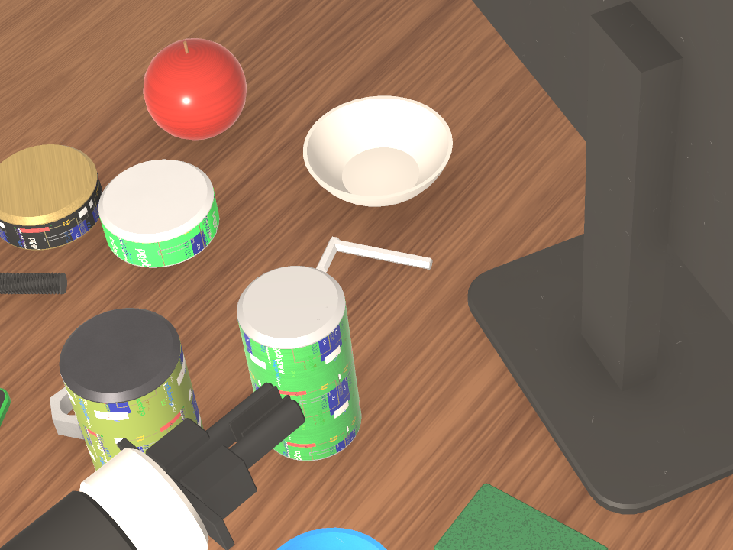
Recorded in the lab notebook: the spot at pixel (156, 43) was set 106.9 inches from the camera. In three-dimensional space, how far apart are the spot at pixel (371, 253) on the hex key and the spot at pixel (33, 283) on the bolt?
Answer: 10.3 inches
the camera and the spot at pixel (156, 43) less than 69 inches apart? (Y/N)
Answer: N
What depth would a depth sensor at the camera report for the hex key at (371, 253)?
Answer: 47.8 inches
